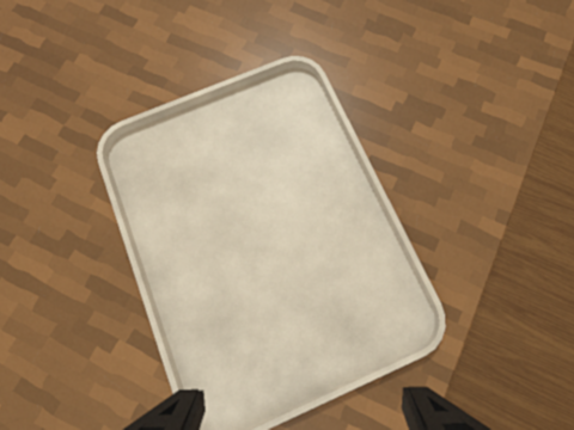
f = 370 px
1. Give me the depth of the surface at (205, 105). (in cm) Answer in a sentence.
The depth at the surface at (205, 105) is 38.5 cm.
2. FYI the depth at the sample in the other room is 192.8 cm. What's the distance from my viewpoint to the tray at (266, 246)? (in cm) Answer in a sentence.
In camera coordinates, the tray at (266, 246) has a depth of 34.8 cm.
